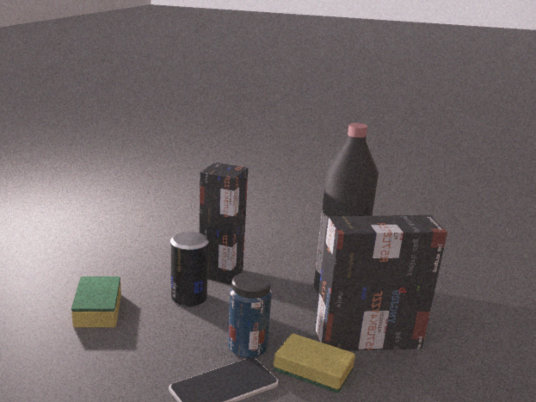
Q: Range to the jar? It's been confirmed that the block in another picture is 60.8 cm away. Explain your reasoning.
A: Real size ≈ 6.1 cm
Edge pixels: (229, 314), (269, 315)
Size in pixels = √((269 - 229)² + (315 - 314)²) = 40 px
Focal length ≈ 620 px
Distance = focal length × real size / size in pixels = 620 × 6.1 / 40 = 94.5 cm
